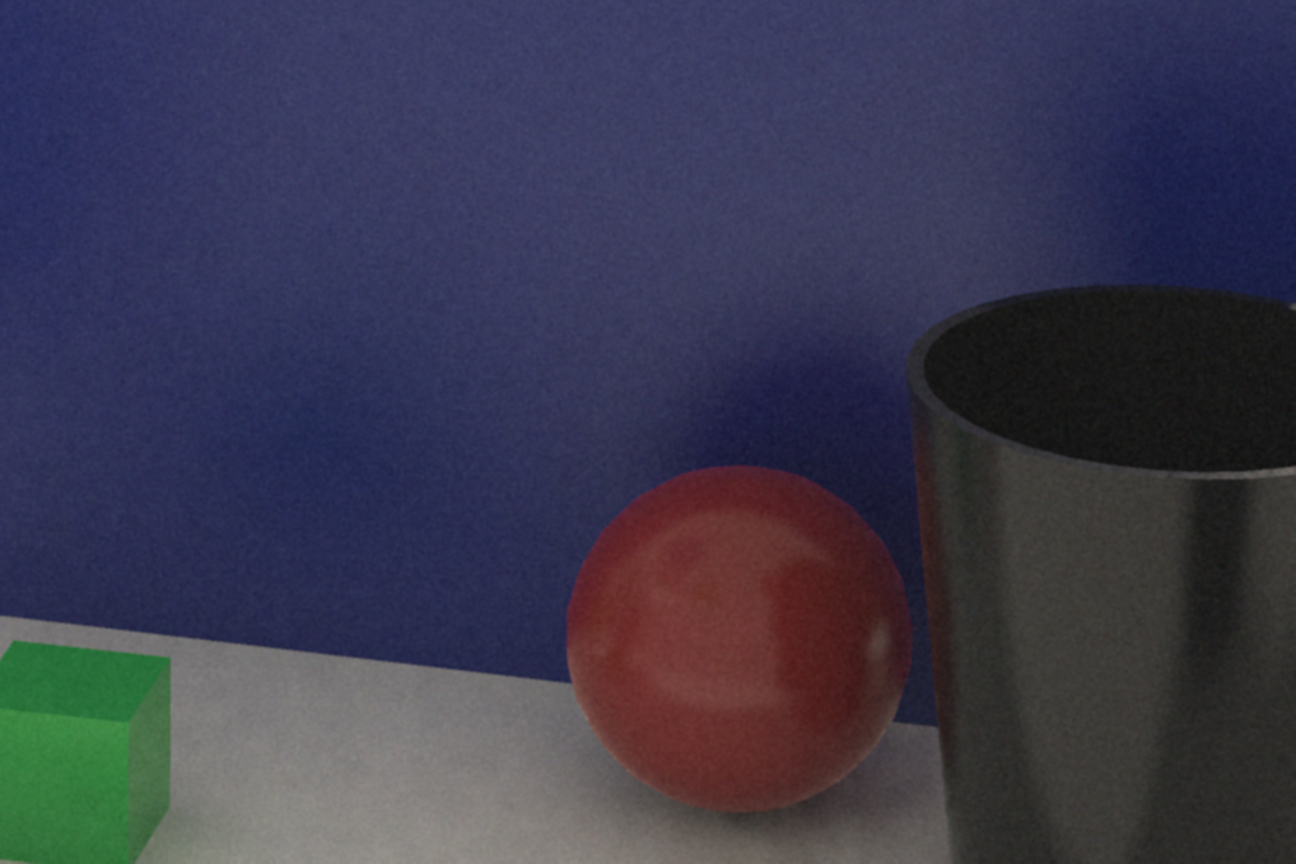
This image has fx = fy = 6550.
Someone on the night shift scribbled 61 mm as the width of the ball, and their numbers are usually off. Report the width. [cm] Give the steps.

Distance from the camera ~ 119.1 cm
Edge pixels: (567, 639), (911, 639)
Size in pixels = 911 - 567 = 344 px
Actual size = distance from the camera * size in pixels / focal length = 119.1 * 344 / 6550 = 6.3 cm
